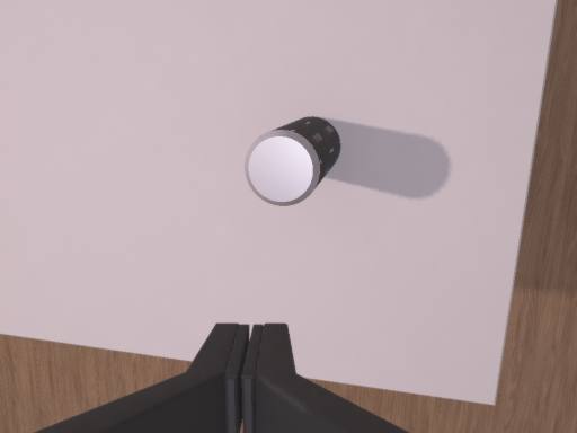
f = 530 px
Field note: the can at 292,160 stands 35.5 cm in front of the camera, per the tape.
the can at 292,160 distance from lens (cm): 35.5
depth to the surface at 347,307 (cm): 51.8
